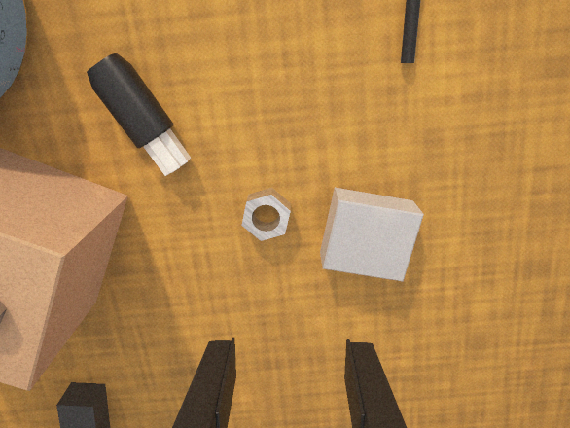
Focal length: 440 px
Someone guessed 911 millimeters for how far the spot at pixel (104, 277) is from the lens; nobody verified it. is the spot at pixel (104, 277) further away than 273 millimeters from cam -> No.
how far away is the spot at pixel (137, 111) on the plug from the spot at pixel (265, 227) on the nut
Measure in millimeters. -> Around 71 millimeters.
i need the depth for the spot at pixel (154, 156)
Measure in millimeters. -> Around 178 millimeters.
